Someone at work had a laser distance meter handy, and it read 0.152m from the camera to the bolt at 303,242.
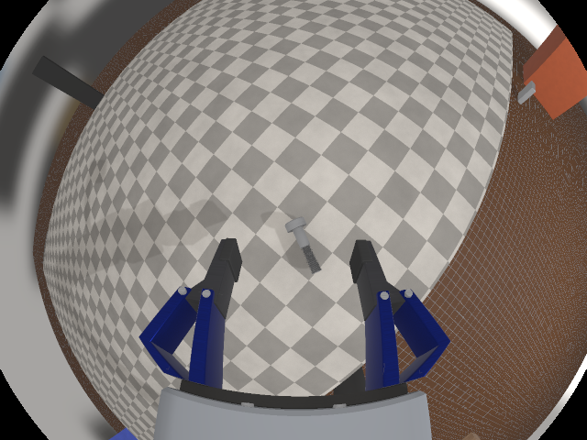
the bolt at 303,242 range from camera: 0.152m
